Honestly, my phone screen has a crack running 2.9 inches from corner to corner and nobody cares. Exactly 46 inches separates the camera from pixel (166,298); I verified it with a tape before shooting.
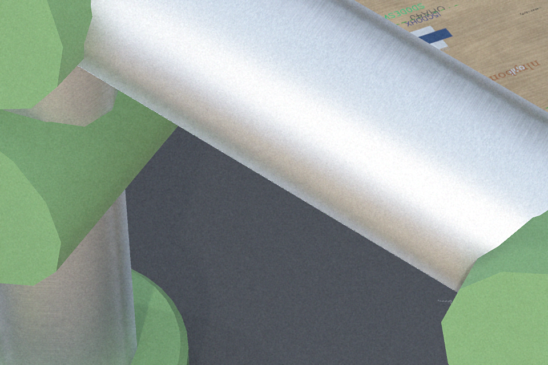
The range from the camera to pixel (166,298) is 46 inches.
